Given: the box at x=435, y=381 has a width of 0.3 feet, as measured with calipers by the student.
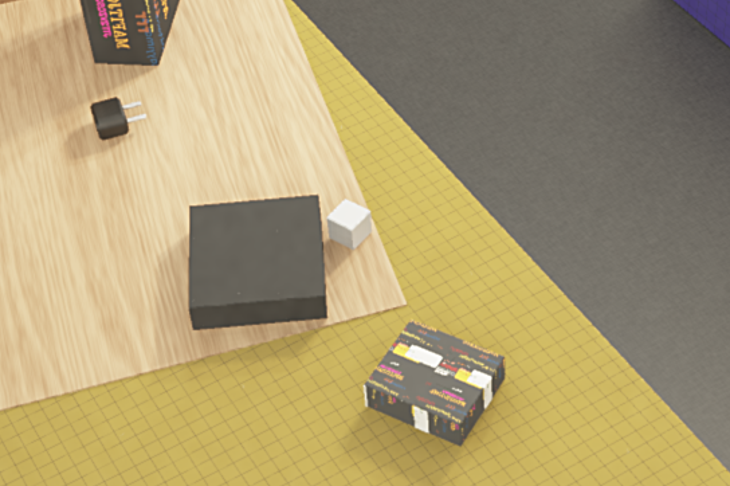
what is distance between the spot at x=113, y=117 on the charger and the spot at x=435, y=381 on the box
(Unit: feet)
1.4 feet
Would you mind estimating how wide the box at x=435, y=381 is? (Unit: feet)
0.3 feet
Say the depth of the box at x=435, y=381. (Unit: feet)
4.3 feet
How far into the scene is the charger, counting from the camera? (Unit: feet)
5.1 feet
